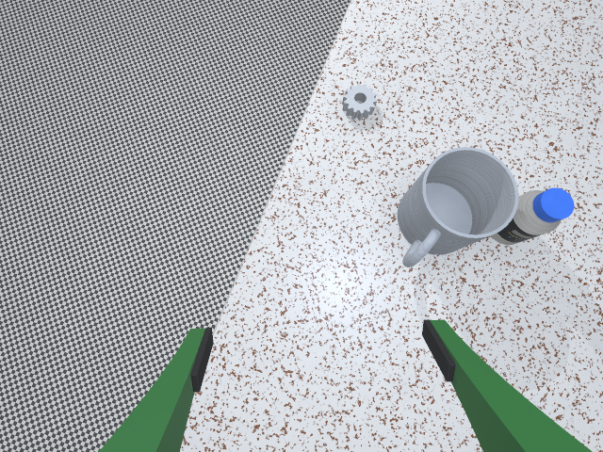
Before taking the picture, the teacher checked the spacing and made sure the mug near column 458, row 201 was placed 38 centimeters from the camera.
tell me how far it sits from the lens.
38 centimeters
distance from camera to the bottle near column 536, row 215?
31.1 centimeters
